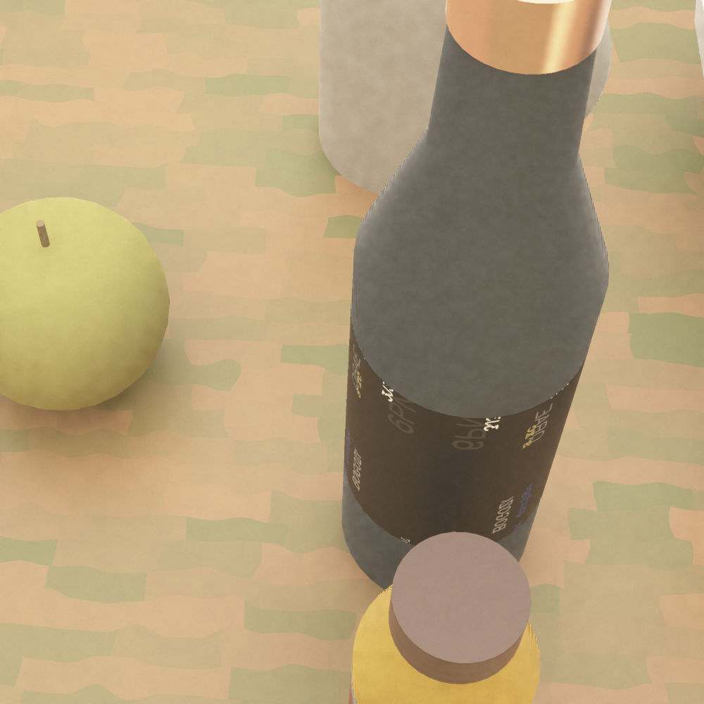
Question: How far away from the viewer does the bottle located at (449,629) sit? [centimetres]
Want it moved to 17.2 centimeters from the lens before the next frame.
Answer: 28.8 centimeters

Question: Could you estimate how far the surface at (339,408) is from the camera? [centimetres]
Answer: 45.7 centimeters

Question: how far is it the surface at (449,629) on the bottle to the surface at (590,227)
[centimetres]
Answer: 9.2 centimeters

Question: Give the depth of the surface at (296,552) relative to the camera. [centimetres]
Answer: 42.8 centimeters

